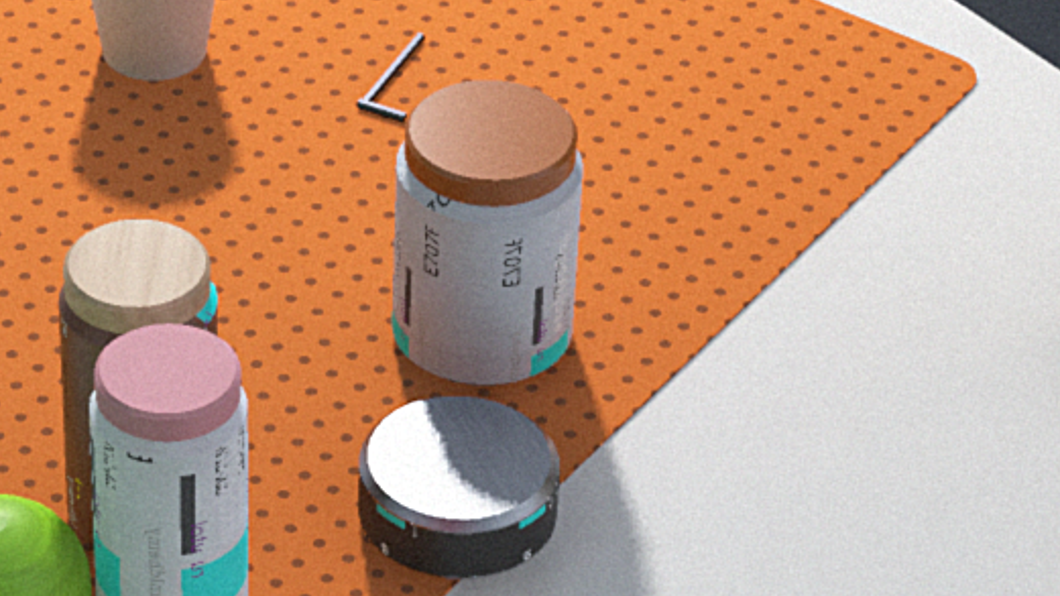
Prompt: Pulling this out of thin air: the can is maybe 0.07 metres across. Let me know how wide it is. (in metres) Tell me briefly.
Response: The can measures 0.08 metres across.

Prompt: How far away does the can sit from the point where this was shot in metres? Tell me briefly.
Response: The can is at a depth of 1.69 metres.

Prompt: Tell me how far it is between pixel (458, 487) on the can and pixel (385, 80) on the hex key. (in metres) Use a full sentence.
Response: The direct distance between pixel (458, 487) on the can and pixel (385, 80) on the hex key works out to 0.33 metres.

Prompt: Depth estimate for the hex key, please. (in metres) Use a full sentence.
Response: In camera coordinates, the hex key has a depth of 1.96 metres.

